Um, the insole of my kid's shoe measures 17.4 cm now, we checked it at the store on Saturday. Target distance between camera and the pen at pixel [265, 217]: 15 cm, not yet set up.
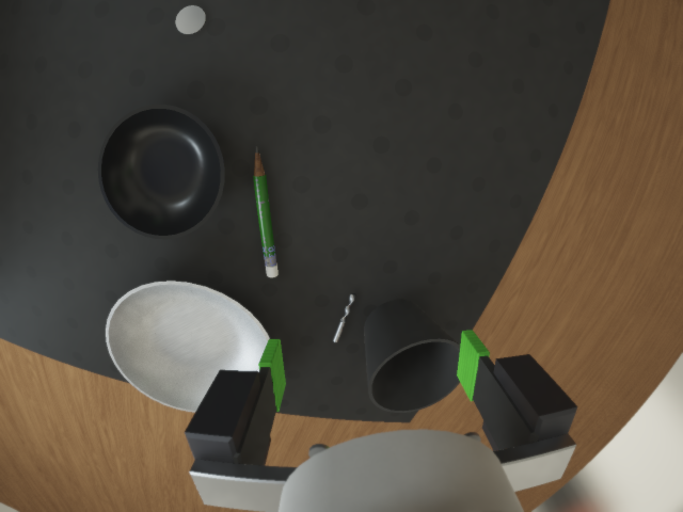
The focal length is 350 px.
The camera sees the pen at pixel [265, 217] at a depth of 26.6 cm.
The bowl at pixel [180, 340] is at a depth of 31.1 cm.
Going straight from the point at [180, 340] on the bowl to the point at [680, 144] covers 241.4 cm.
